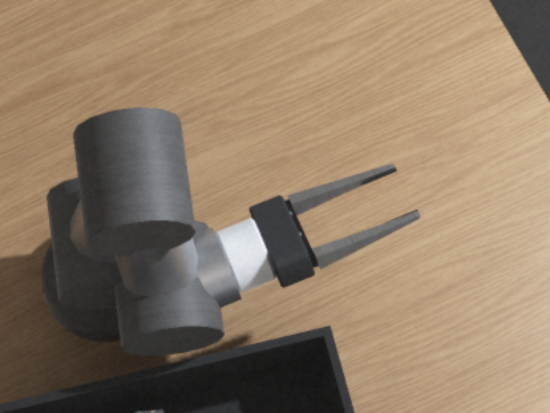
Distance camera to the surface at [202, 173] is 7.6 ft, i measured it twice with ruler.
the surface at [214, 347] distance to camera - 7.4 ft
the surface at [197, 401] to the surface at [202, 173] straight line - 0.8 ft
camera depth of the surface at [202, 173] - 7.6 ft
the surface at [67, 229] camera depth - 6.9 ft
